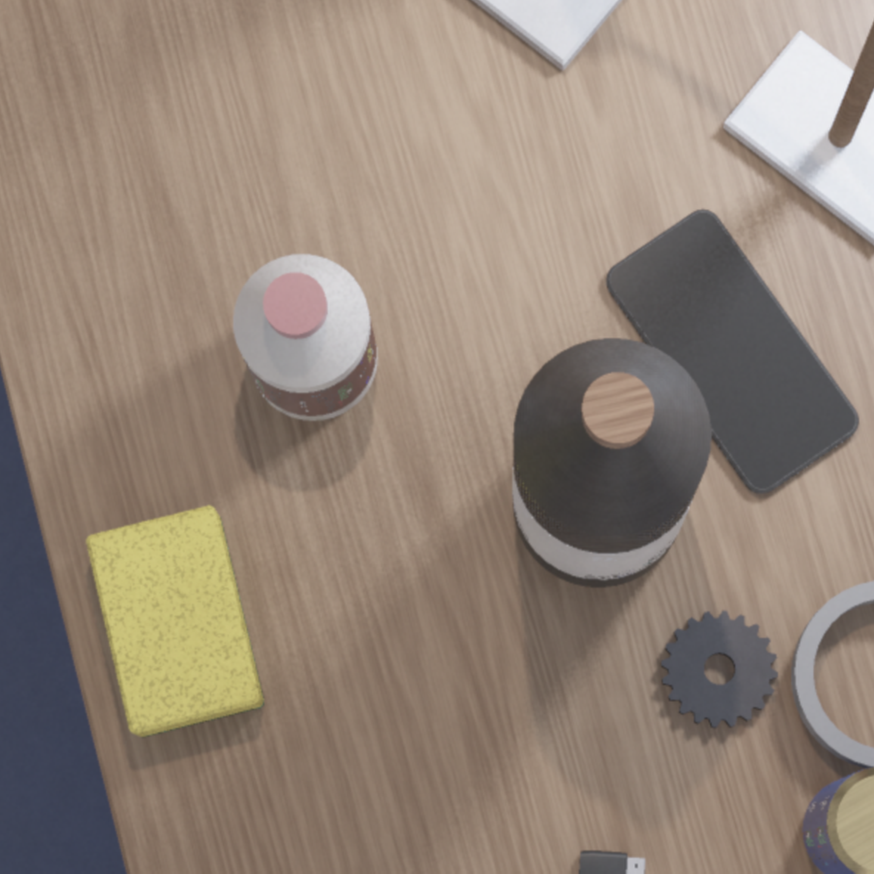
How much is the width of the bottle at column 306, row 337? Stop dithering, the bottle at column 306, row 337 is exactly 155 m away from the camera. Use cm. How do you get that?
155 m can't be right, so I'll go by the picture.
Depth ~ 155.1 cm
Edges: (241, 354), (370, 321)
Apparent size = sqrt((370 - 241)**2 + (354 - 321)**2) = 133 px
Focal length ~ 3210 px
Actual size = depth * apparent size / focal length = 155.1 * 133 / 3210 = 6.4 cm
